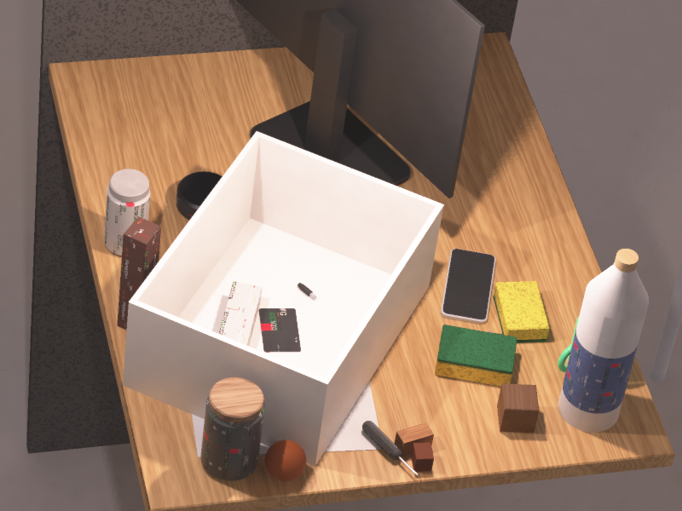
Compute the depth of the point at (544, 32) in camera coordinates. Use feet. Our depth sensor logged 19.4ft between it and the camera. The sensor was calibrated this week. 19.4ft
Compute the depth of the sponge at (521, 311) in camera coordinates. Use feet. ~12.9ft
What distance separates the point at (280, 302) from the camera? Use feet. ~12.9ft
